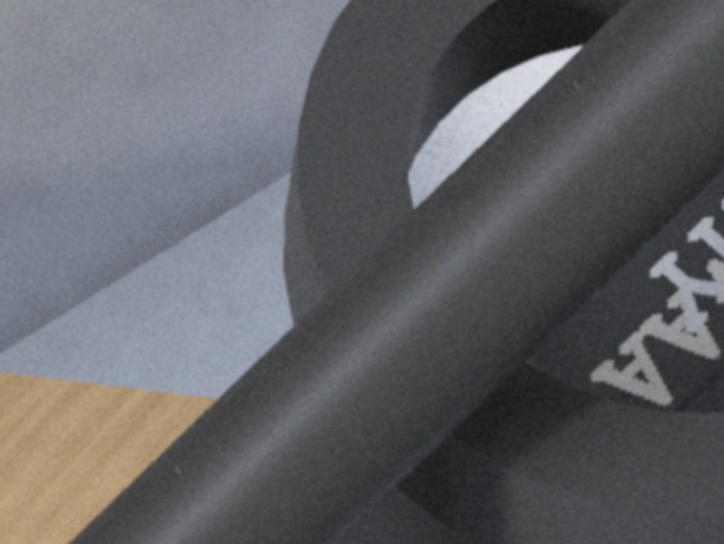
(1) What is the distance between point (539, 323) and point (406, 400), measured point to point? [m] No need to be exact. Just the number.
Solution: 0.02
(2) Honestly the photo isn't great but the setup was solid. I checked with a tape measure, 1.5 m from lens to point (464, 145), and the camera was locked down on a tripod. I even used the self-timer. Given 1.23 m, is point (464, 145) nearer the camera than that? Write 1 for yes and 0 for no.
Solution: 0
